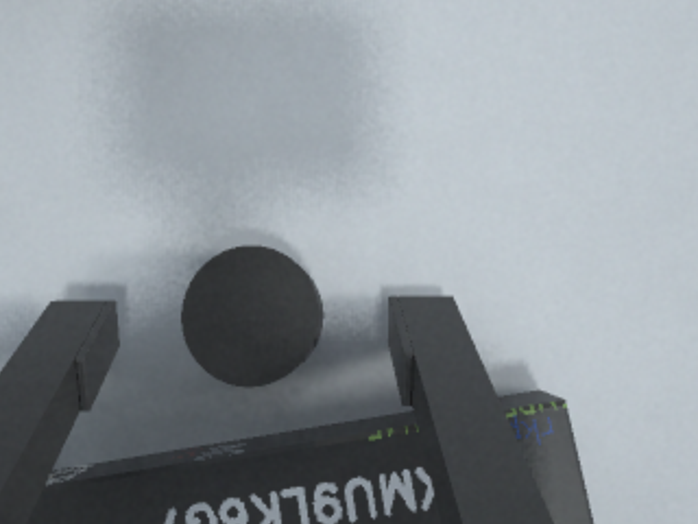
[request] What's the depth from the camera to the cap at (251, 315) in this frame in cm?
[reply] Roughly 14.1 cm.
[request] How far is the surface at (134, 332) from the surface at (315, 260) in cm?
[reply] Roughly 4.1 cm.
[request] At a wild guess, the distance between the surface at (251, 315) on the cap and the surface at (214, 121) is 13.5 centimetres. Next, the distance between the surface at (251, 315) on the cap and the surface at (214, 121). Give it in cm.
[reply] Roughly 4.8 cm.
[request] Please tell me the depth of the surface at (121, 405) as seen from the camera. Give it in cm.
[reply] Roughly 15.8 cm.
